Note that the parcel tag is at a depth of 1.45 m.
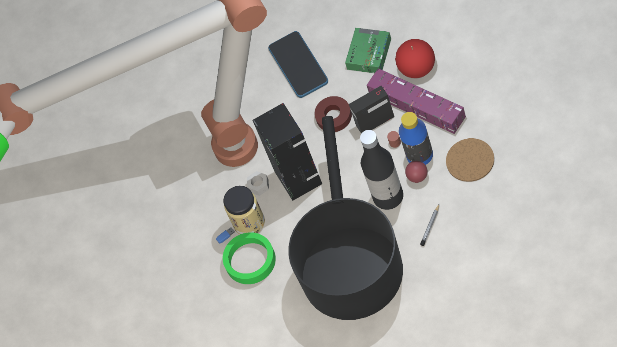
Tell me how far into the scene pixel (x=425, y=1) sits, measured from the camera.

about 4.21 m

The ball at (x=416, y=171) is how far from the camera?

about 3.98 m

